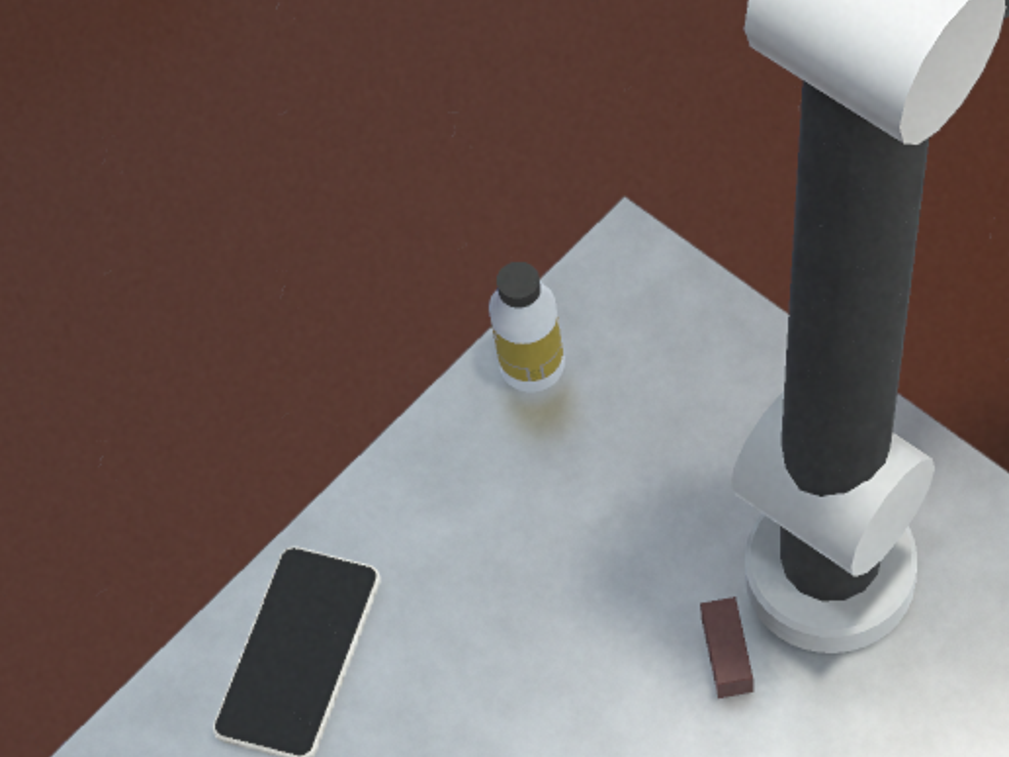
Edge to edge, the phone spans 0.07 m.
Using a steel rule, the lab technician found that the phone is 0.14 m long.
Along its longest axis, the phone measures 0.14 m.
